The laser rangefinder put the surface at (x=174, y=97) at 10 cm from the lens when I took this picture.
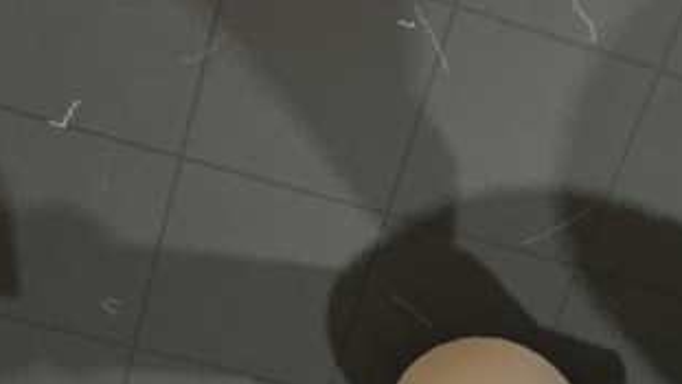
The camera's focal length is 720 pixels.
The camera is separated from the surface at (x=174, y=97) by 10 cm.
